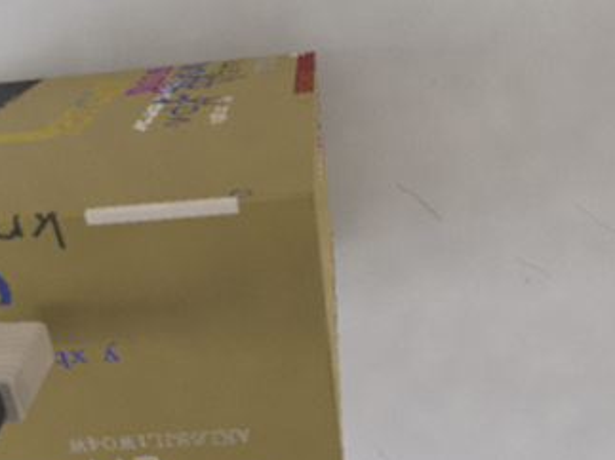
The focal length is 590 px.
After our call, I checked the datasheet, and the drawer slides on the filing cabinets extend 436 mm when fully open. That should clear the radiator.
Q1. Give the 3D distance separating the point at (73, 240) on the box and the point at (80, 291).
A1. 11 mm

